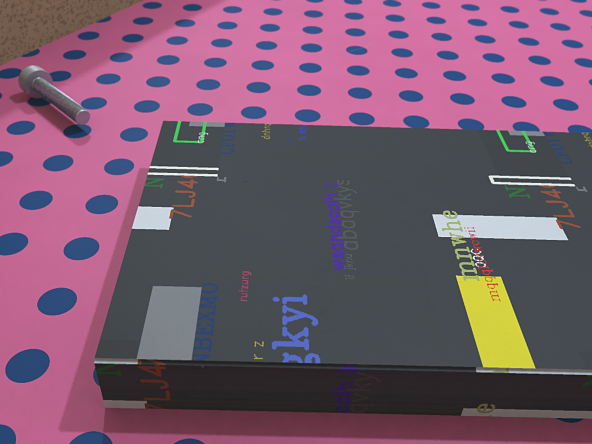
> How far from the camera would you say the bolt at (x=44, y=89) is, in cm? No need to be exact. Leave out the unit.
31
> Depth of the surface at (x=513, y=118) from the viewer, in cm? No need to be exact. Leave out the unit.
33
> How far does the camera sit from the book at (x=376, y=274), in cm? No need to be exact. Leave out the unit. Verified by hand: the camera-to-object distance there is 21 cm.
21
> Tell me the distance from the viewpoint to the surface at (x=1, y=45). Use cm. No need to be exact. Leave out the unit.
36
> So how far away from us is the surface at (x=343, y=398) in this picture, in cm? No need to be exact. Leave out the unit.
19
